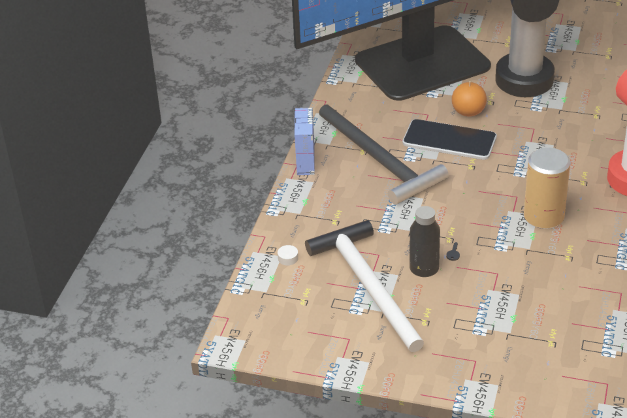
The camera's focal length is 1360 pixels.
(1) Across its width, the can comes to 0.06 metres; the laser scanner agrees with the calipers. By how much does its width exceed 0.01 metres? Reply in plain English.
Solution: Going by the figure you gave, it's 0.05 metres.
